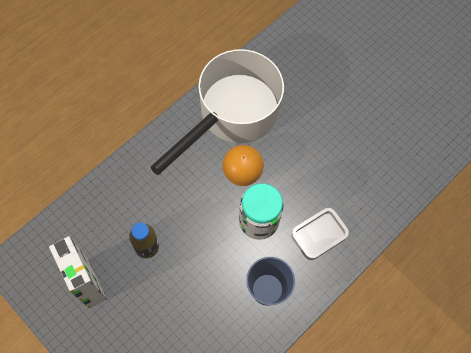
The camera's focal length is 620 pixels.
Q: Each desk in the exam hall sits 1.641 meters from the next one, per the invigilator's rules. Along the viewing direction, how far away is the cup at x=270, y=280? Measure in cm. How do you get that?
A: Real span ≈ 8.8 cm
Edges: (246, 285), (294, 276)
Span in pixels = √((294 − 246)² + (285 − 276)²) = 49 px
Distance from the camera = focal length × real span ÷ span in pixels = 620 × 8.8 ÷ 49 = 111.3 cm
